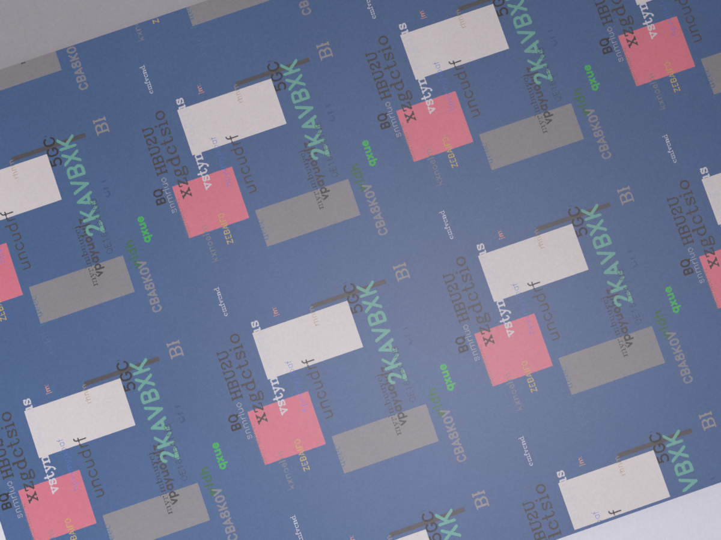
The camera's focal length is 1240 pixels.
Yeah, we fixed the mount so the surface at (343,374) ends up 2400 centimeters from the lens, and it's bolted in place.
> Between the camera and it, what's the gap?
2400 centimeters can't be right. It looks like about 32.7 centimeters.
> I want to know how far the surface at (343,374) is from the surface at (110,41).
11 centimeters
